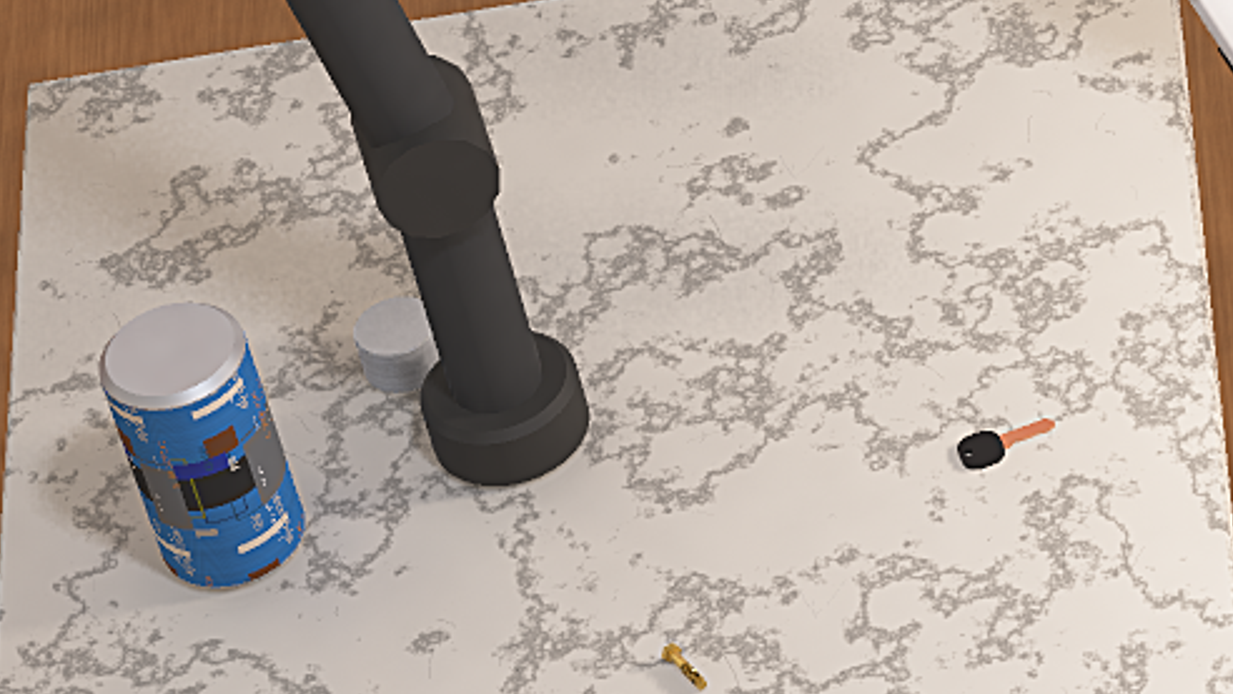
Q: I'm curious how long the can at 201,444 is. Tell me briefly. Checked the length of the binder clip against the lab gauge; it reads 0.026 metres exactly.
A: Maybe 0.13 metres.
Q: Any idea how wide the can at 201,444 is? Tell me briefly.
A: Maybe 0.06 metres.
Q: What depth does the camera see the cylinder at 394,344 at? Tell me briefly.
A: The cylinder at 394,344 sits about 3.52 metres away.
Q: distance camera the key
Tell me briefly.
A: Roughly 3.43 metres.
